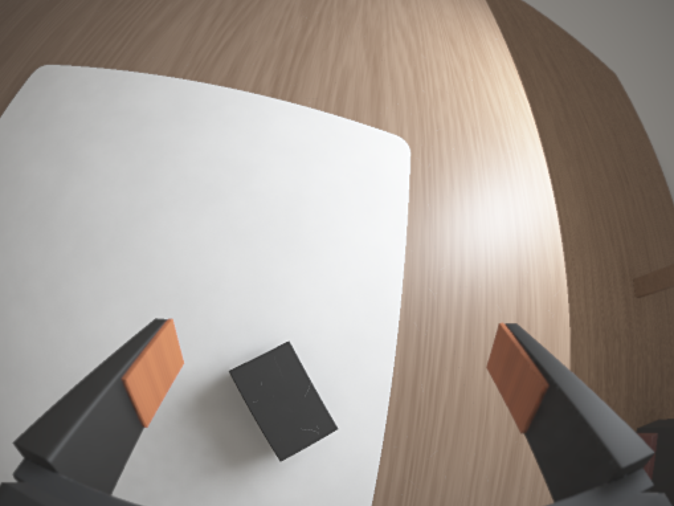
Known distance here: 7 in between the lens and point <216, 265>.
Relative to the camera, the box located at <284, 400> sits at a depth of 6 in.
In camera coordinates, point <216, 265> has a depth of 7 in.
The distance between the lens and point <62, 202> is 6 in.
